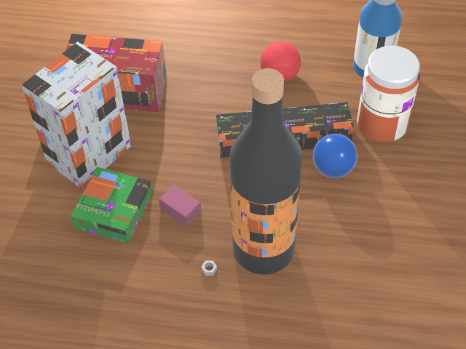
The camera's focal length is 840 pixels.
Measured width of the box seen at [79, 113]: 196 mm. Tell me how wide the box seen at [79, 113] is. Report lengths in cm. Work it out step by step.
Physical size = 19.6 cm (given)
There's nothing to calculate: the width is 19.6 cm.
